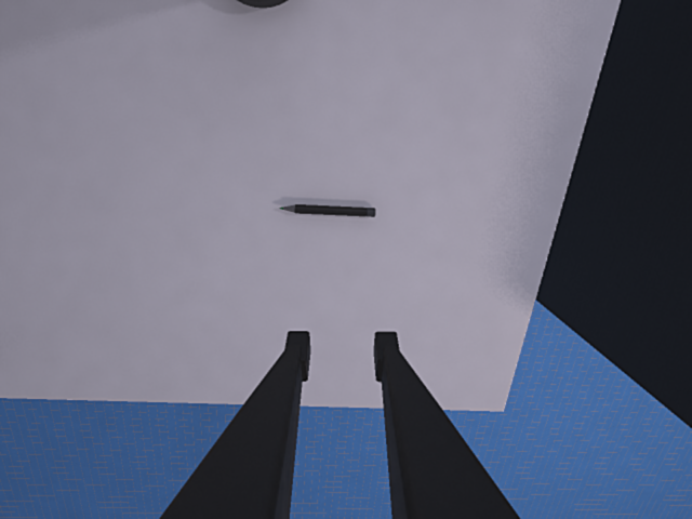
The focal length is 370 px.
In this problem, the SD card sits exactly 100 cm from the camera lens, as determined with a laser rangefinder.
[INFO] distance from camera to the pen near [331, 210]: 36.8 cm
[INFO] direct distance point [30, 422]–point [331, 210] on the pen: 165.3 cm
